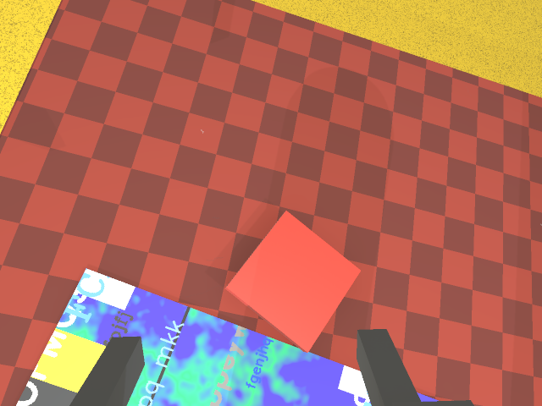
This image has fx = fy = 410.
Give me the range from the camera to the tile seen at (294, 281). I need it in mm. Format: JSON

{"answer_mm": 239}

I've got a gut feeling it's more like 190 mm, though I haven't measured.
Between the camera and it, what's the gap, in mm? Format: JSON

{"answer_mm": 239}

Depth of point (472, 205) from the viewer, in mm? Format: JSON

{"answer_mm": 293}

